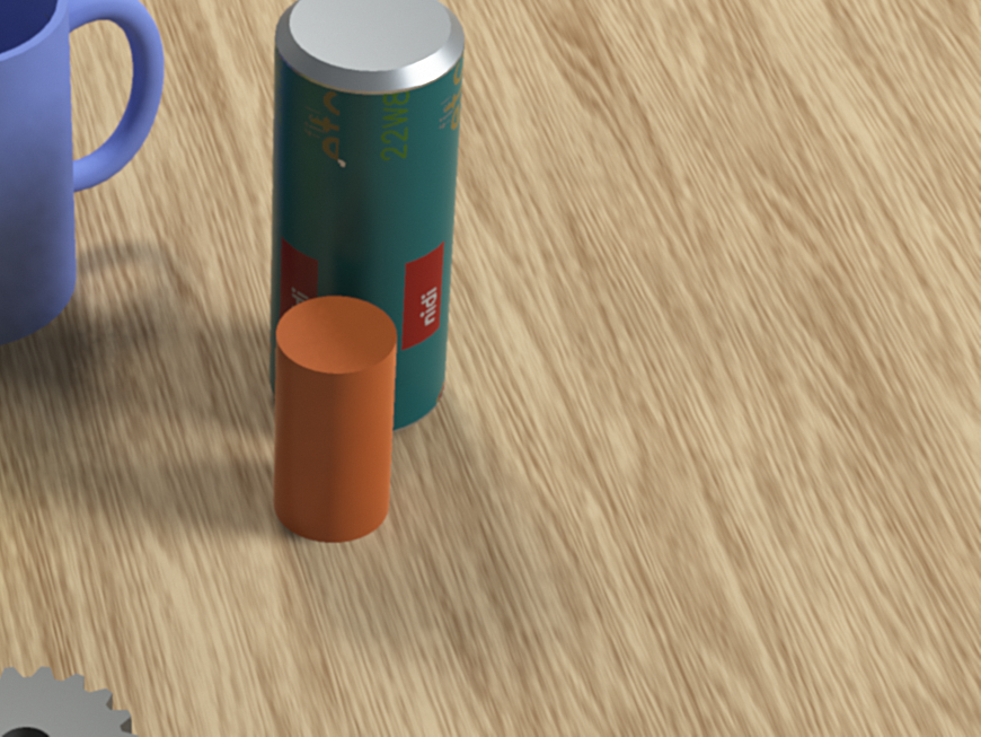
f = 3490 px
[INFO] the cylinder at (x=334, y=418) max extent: 7 cm
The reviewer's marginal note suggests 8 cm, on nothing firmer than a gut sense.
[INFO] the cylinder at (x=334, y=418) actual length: 7 cm
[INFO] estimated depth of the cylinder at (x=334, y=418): 97 cm
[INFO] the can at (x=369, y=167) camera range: 97 cm
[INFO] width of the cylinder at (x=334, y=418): 3 cm
